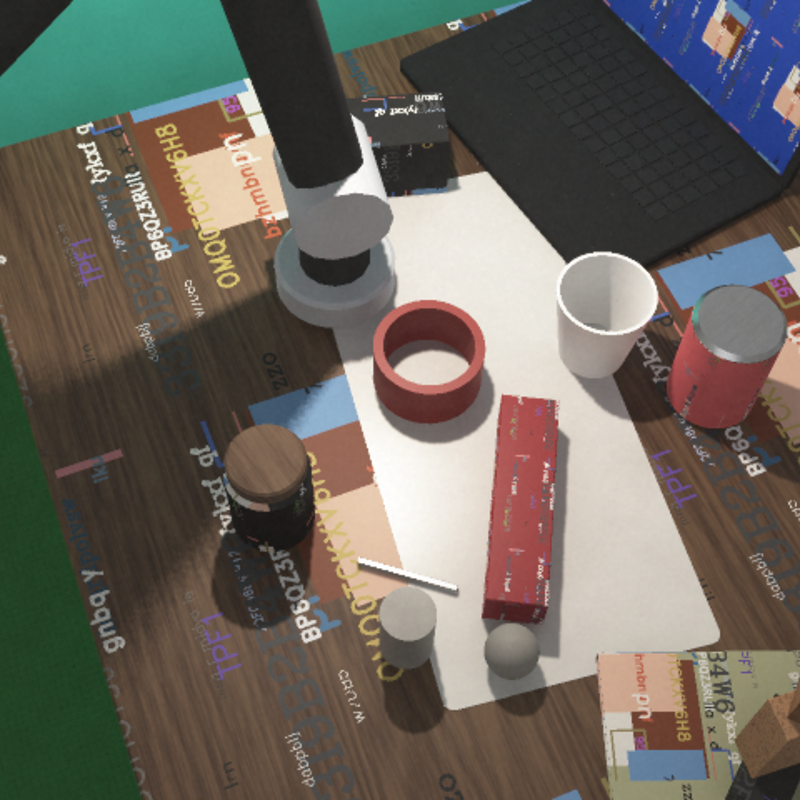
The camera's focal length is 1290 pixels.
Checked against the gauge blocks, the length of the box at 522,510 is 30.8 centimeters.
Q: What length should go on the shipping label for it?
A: 30.8 centimeters.
